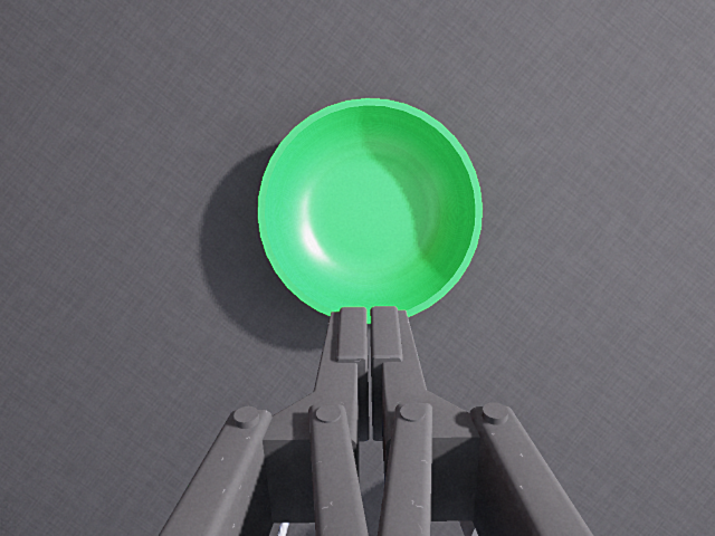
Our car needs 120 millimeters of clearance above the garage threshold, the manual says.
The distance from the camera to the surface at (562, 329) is 291 millimeters.
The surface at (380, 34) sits 280 millimeters from the camera.
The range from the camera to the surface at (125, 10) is 278 millimeters.
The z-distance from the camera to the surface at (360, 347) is 129 millimeters.
